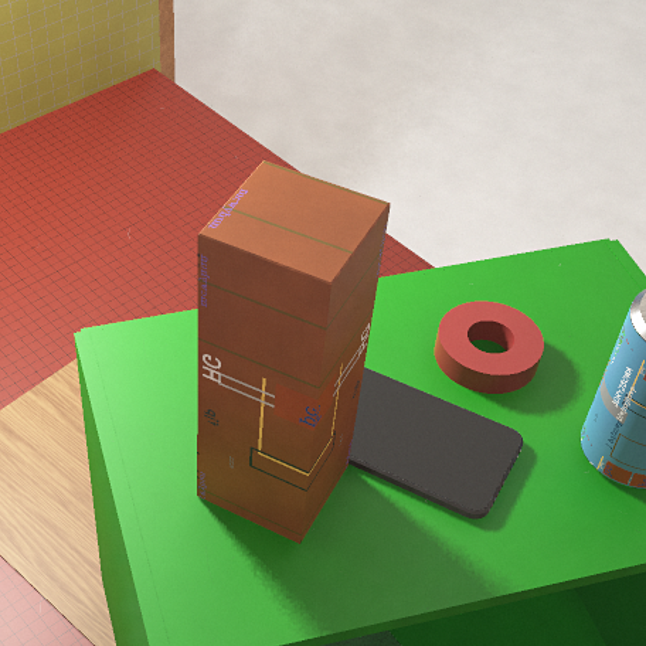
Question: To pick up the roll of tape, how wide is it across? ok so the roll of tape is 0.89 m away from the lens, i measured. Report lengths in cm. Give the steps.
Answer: Depth = 89.0 cm (your figure)
Opposite edges: (436, 335), (540, 359)
Span in pixels = √((540 - 436)² + (359 - 335)²) = 107 px
Focal length ≈ 1110 px
Real span = depth · span in pixels / focal length = 89.0 · 107 / 1110 = 8.6 cm
